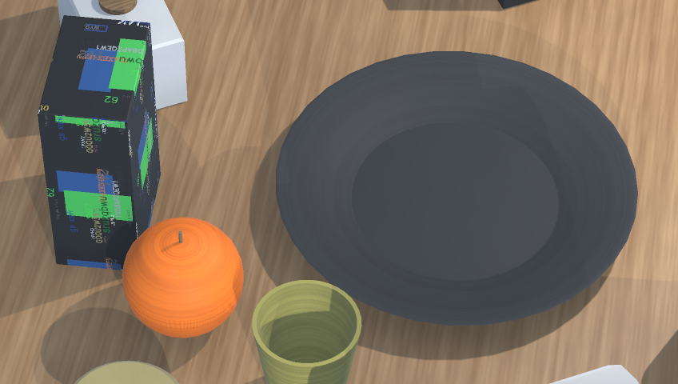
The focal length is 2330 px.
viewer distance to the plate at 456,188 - 1.7 meters.
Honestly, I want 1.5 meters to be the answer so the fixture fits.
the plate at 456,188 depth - 1.7 meters.
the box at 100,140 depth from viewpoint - 1.6 meters.
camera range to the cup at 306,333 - 1.6 meters.
